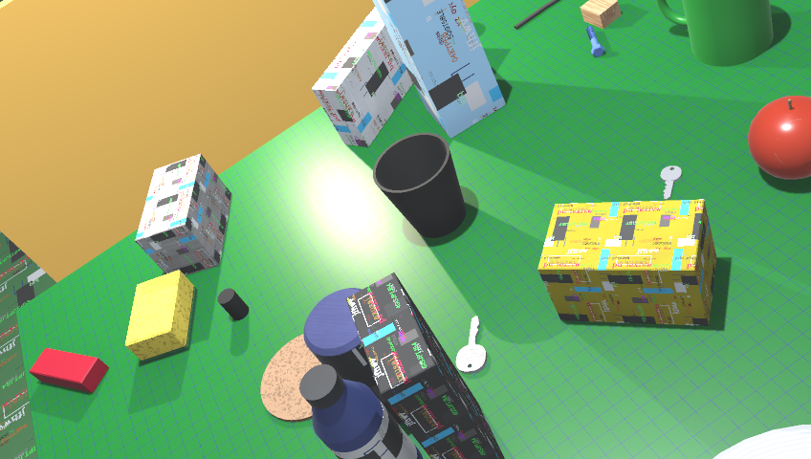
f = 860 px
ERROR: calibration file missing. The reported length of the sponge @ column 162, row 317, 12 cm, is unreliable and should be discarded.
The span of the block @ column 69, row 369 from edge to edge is 4 cm.
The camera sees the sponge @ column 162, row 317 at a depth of 91 cm.
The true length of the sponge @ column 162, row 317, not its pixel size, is 9 cm.
